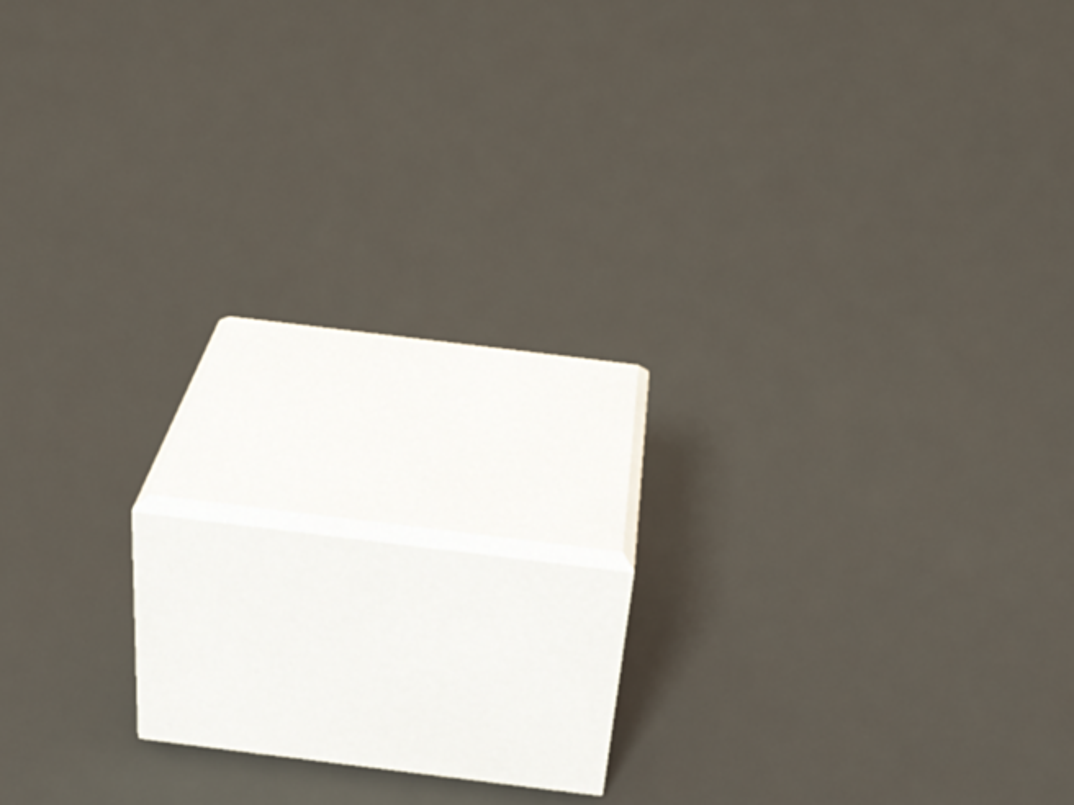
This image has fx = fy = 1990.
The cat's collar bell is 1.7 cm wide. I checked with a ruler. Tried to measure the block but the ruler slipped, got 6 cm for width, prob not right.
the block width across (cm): 5
